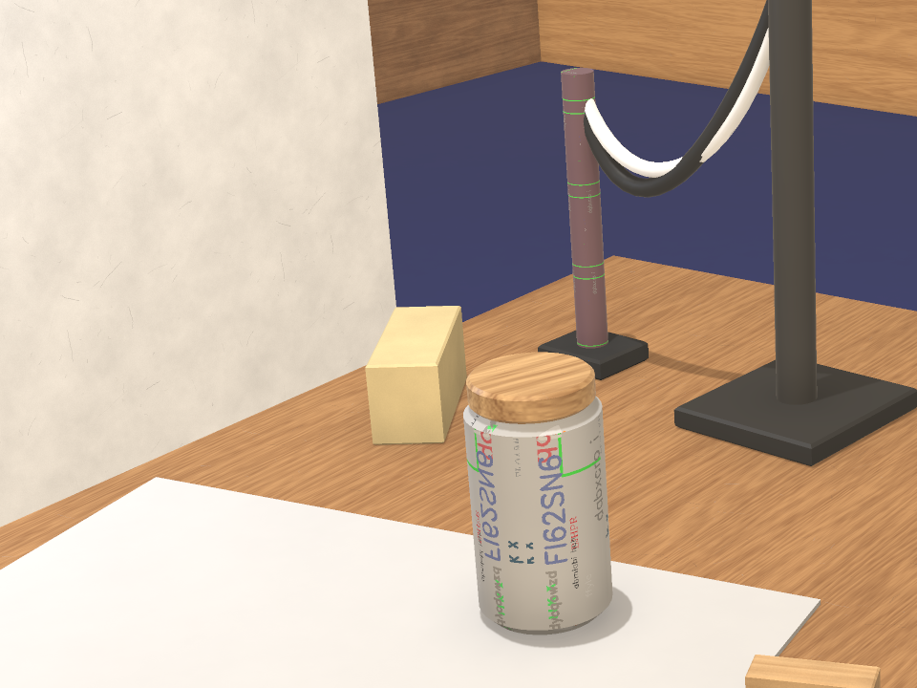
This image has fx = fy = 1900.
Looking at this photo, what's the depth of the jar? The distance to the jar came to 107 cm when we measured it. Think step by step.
Distance = 107.0 cm (from the question)
Answer: 107.0 cm
